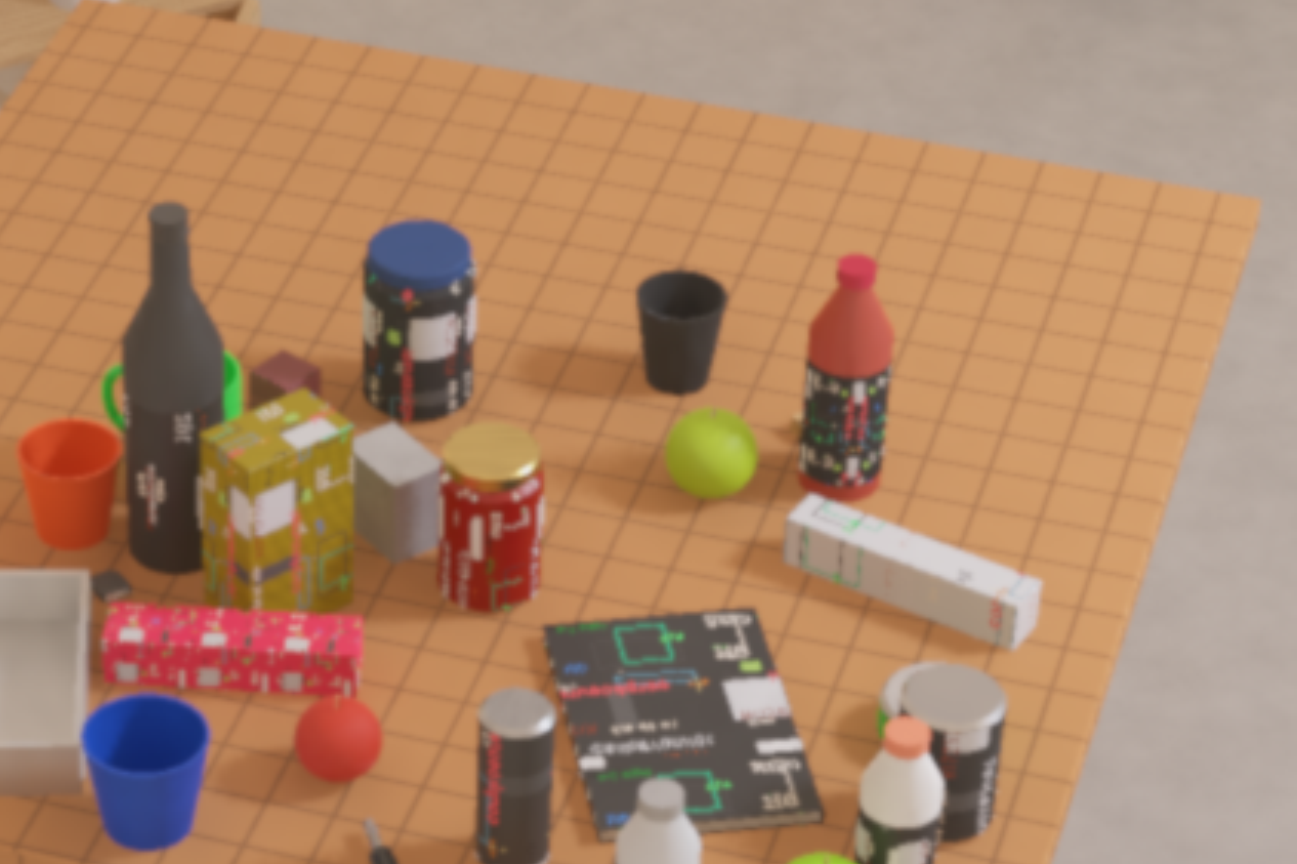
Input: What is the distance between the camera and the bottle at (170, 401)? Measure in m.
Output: It's roughly 3.35 m from the lens.
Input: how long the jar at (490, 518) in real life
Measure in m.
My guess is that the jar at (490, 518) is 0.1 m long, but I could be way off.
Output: It's about 0.14 m long.
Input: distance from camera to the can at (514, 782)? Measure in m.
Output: Around 3.12 m.
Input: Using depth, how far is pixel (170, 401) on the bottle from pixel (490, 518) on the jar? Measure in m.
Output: I'd say 0.25 m.
